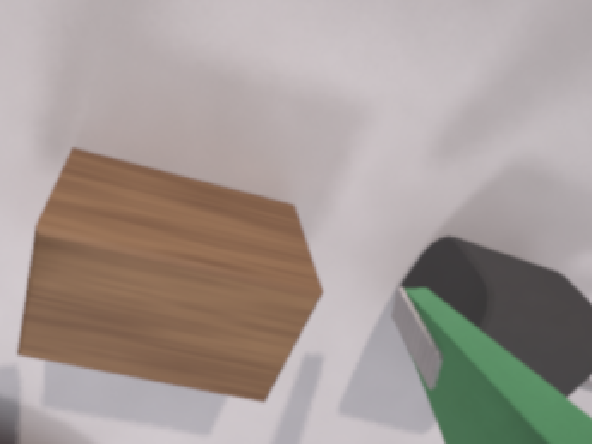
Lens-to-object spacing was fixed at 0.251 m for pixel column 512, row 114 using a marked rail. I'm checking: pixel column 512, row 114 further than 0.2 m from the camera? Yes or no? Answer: yes
